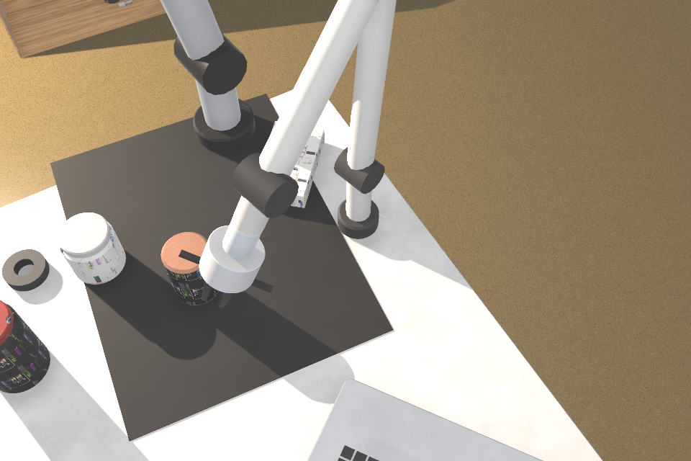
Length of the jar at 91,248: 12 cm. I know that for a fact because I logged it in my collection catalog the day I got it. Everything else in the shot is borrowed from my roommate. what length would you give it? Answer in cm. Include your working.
True size = 12.0 cm (your figure)
So the length is 12.0 cm.
